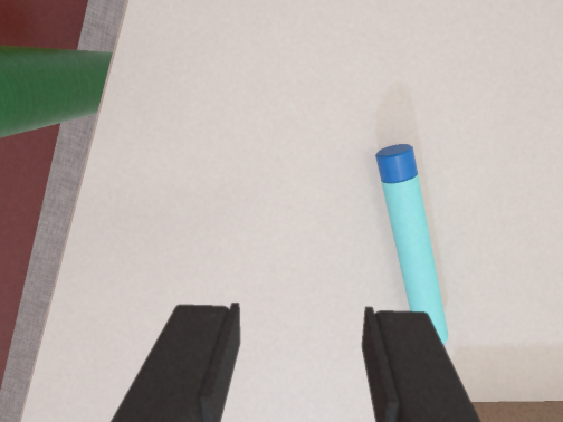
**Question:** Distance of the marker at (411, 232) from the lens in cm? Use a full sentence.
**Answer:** Along the camera's viewing axis, the marker at (411, 232) is 18.6 cm out.

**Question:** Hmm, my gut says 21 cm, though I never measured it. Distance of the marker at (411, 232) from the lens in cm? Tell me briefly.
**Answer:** The marker at (411, 232) is at a depth of 18.6 cm.

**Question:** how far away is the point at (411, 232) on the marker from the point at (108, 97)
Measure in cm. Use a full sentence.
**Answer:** Measured in 3D, the distance from the point at (411, 232) on the marker to the point at (108, 97) is 16.2 cm.

